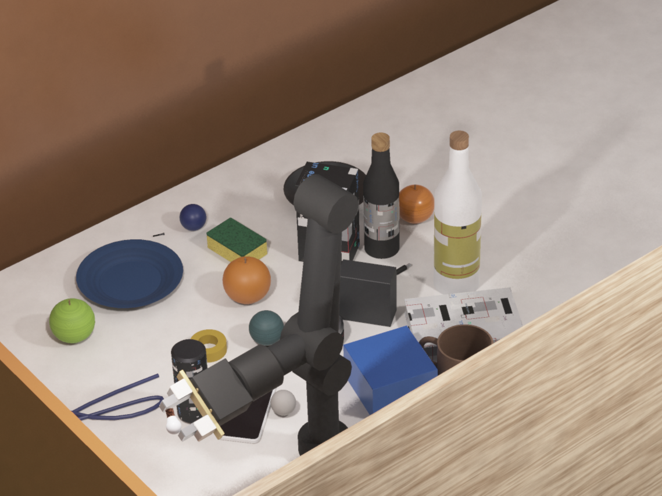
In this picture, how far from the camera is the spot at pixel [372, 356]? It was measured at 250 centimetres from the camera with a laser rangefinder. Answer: 250 centimetres.
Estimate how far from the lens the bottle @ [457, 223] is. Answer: ~258 centimetres.
